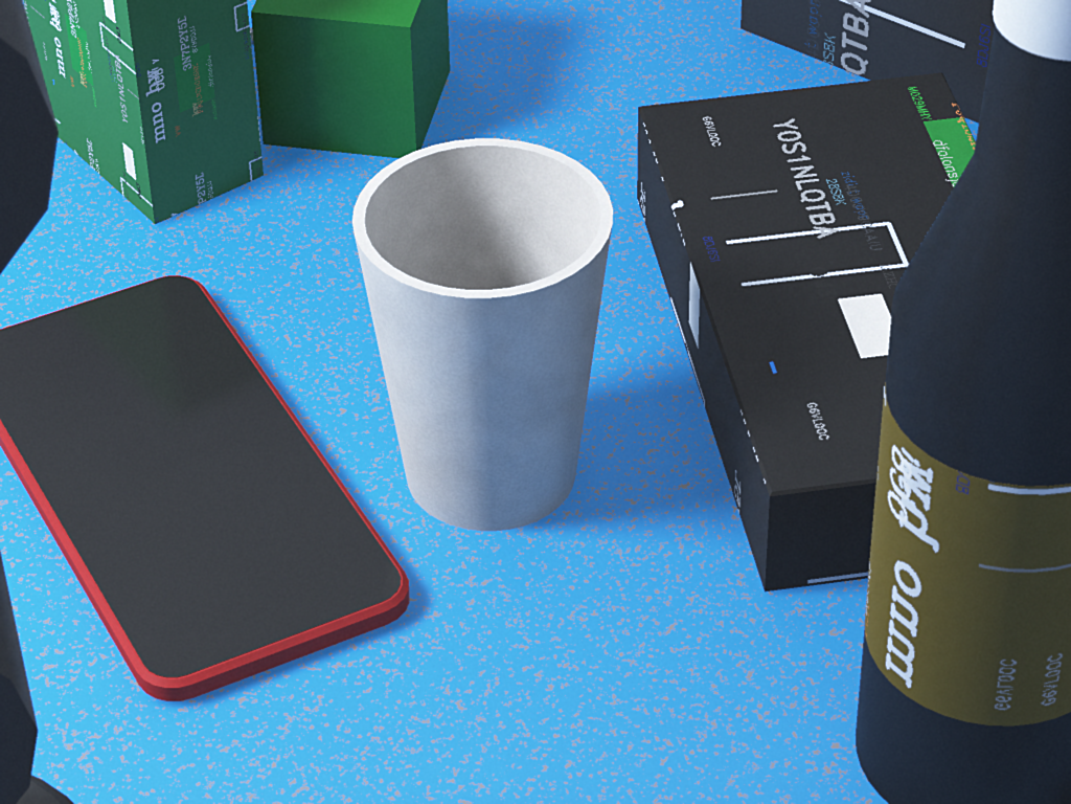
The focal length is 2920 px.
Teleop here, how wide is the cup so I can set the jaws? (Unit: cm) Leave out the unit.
5.7
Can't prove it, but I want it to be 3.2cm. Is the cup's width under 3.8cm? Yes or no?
No.
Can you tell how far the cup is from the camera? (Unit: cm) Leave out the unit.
72.9
